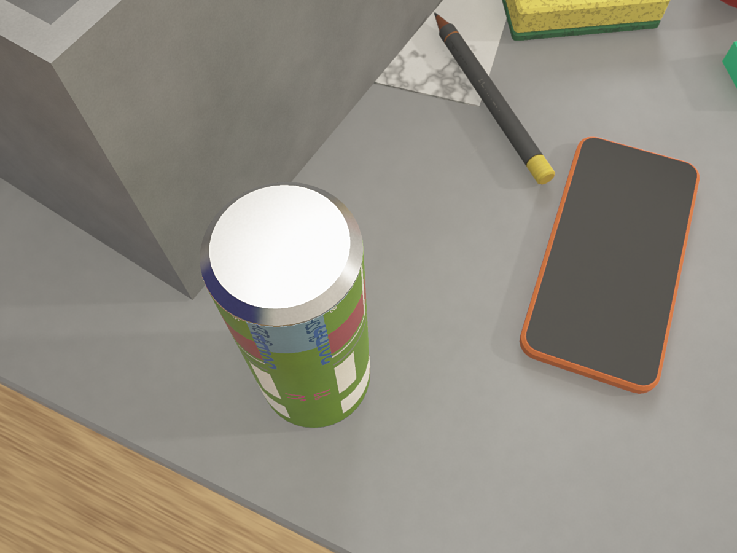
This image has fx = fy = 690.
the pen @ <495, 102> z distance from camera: 39.8 centimetres.
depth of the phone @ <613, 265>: 35.3 centimetres.
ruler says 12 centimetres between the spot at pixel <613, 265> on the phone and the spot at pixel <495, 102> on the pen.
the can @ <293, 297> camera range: 21.4 centimetres.
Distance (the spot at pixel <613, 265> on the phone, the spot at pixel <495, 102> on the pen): 12 centimetres.
